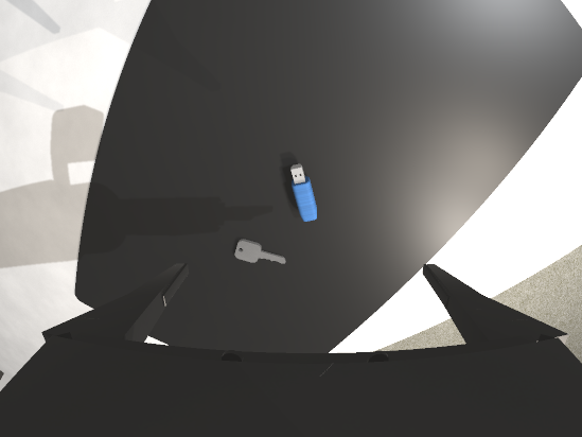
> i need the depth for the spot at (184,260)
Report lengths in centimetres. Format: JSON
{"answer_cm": 30}
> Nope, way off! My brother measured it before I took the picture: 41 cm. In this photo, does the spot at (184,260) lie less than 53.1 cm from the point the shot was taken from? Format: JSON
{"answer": true}
